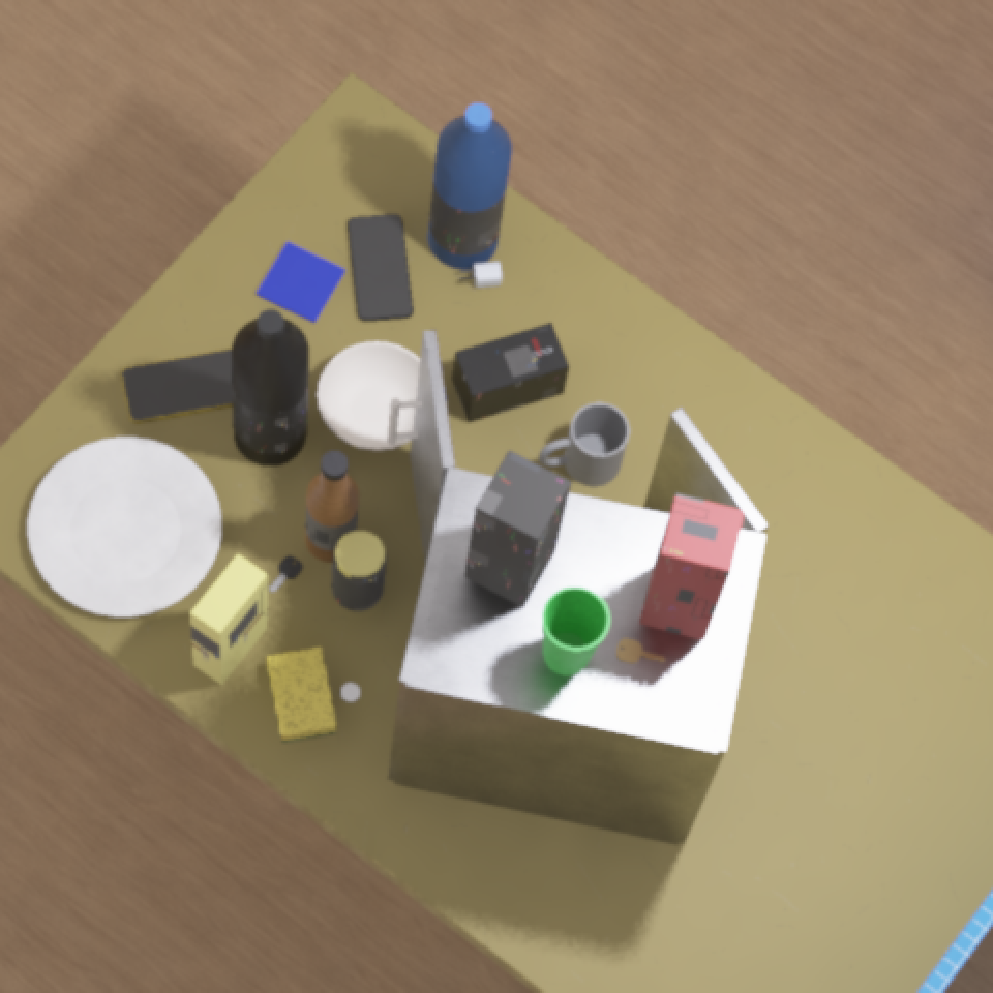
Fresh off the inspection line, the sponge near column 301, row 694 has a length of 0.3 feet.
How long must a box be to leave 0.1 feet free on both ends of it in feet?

0.5

